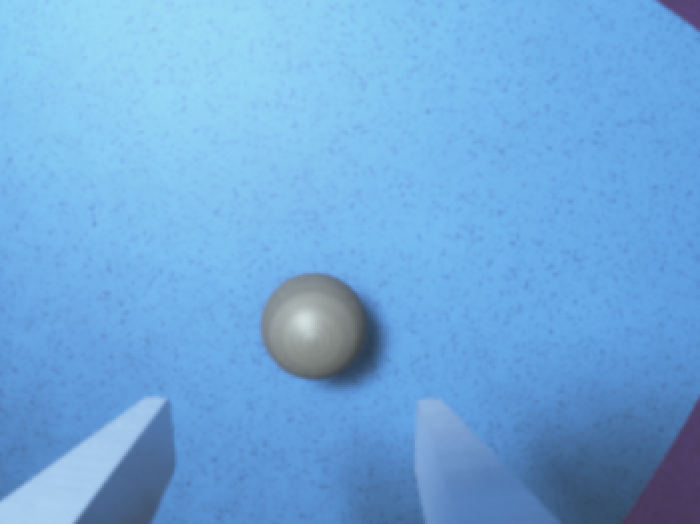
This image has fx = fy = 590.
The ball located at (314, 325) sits 198mm from the camera.
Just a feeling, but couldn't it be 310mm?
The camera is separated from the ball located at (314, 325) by 198mm.
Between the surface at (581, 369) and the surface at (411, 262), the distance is 92mm.
